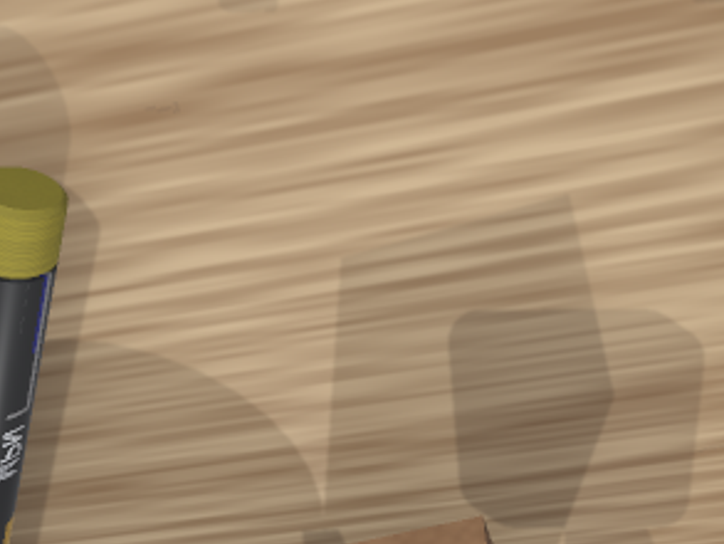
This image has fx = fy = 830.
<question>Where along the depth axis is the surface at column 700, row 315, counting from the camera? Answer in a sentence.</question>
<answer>In camera coordinates, the surface at column 700, row 315 has a depth of 0.151m.</answer>
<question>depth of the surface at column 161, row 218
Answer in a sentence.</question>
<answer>The surface at column 161, row 218 sits 0.143m from the camera.</answer>
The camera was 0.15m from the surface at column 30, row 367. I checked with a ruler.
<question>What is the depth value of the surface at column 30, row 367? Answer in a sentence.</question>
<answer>The depth at the surface at column 30, row 367 is 0.15m.</answer>
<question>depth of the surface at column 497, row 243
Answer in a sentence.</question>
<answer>The surface at column 497, row 243 has a depth from the camera of 0.147m.</answer>
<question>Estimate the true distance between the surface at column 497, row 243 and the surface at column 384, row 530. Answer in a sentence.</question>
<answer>The direct distance between the surface at column 497, row 243 and the surface at column 384, row 530 works out to 0.077m.</answer>
